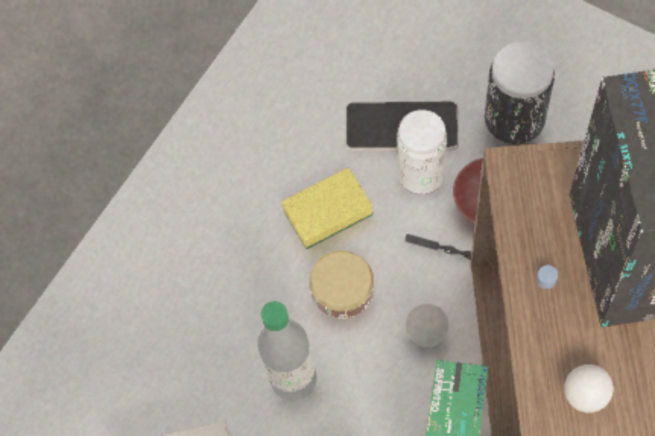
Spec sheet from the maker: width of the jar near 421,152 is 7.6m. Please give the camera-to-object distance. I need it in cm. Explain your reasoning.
7.6m can't be right, so I'll go by the picture.
True size ≈ 5.9 cm
Opposite edges: (398, 151), (444, 151)
Apparent size = 444 - 398 = 46 px
Focal length ≈ 1170 px
Depth = focal length * true size / apparent size = 1170 * 5.9 / 46 = 150.1 cm
